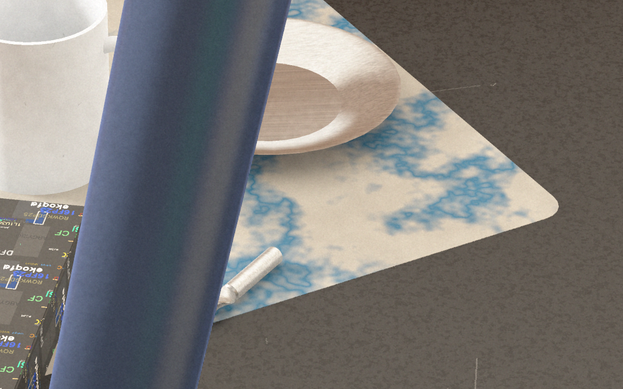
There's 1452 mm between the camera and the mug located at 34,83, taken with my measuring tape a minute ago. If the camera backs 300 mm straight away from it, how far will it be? 1752 mm
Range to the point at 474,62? 1643 mm
